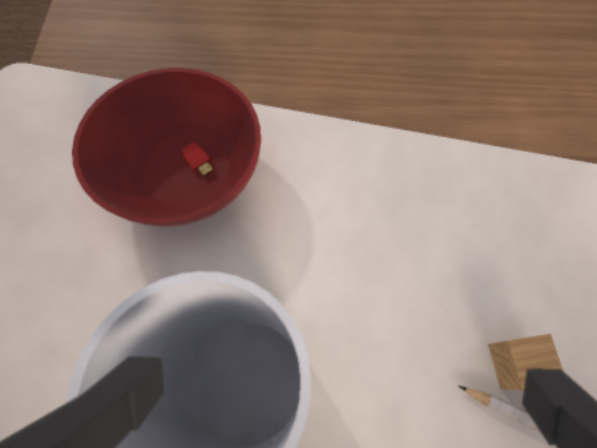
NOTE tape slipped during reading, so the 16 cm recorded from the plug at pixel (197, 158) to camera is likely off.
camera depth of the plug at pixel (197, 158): 26 cm
